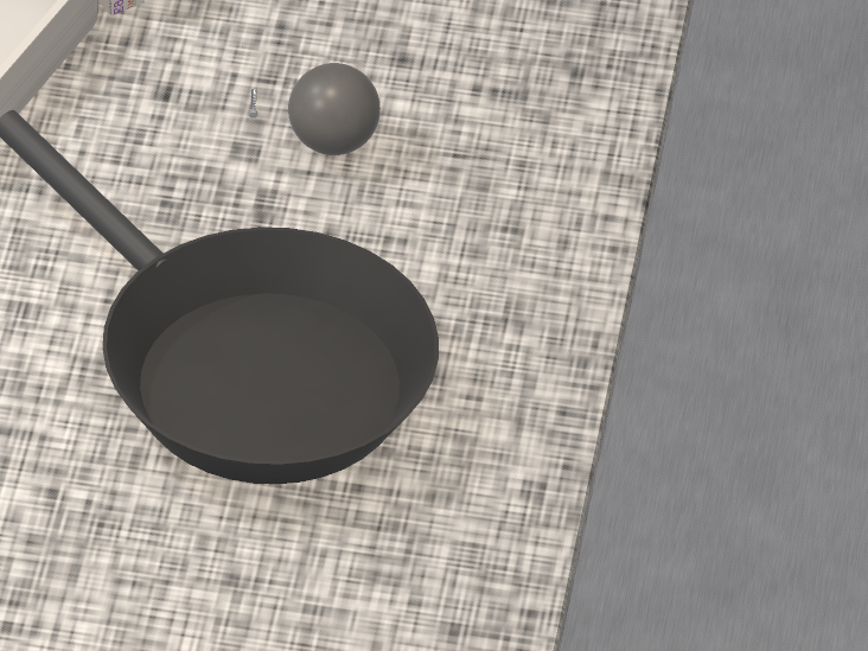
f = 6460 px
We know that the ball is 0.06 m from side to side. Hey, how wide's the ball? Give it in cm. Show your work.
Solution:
Actual span = 6.0 cm (given)
There's nothing to calculate: the width is 6.0 cm.
